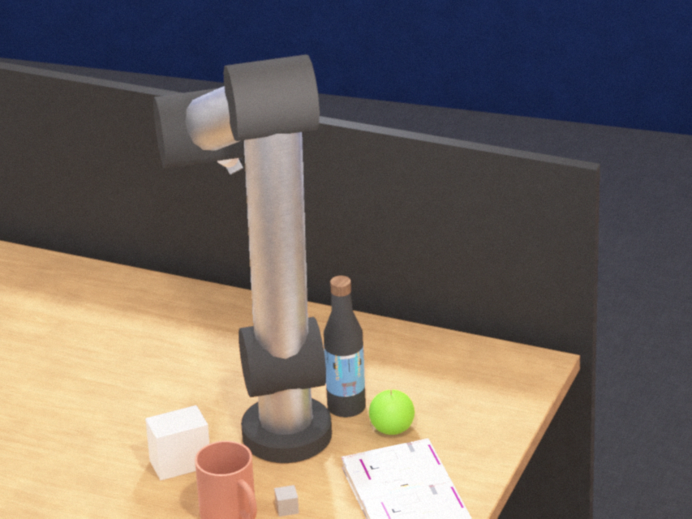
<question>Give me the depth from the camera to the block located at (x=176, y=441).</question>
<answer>3.64 m</answer>
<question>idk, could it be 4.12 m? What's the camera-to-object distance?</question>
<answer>3.64 m</answer>
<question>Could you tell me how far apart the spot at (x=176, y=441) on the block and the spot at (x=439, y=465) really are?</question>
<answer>0.39 m</answer>
